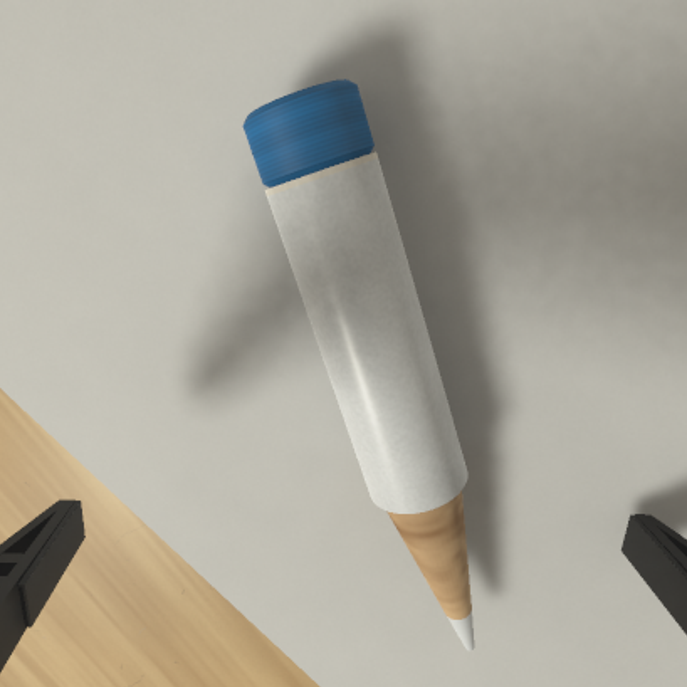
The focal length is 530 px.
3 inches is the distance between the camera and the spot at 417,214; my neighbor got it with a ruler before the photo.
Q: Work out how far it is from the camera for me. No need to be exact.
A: Based on your figure, 3 inches.
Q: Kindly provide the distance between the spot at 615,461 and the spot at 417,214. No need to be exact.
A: It comes to 2 inches.
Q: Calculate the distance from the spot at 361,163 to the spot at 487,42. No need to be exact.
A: I get 1 inch.
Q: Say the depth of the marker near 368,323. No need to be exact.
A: The depth is 3 inches.
